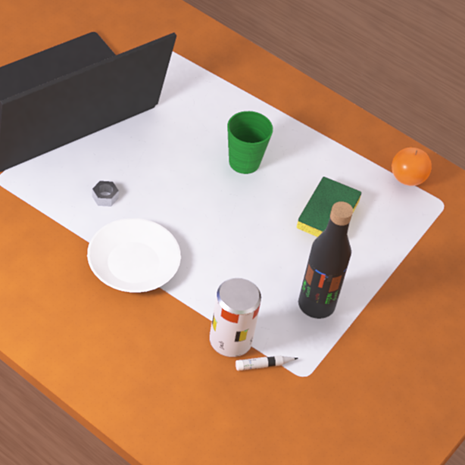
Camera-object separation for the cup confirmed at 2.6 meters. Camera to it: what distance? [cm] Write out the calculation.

Distance ≈ 260.0 cm (from the question)
Answer: 260.0 cm
